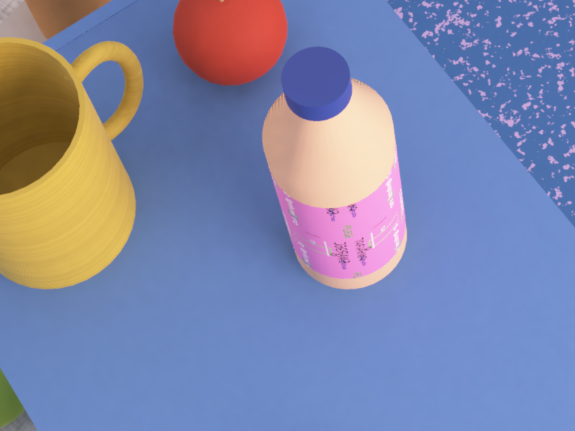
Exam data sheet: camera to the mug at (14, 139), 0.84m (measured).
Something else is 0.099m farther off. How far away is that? 0.939m
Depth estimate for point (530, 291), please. 0.788m
